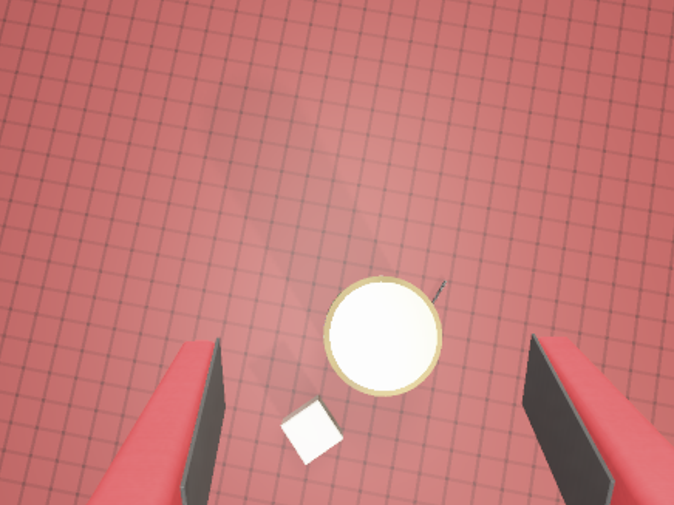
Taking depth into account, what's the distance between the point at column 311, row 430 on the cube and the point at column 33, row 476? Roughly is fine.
I get 9 in.

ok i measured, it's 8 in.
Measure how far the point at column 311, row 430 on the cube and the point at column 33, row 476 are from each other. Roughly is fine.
Straight line: 8 in.

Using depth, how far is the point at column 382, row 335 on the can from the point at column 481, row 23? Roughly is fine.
It comes to 11 in.

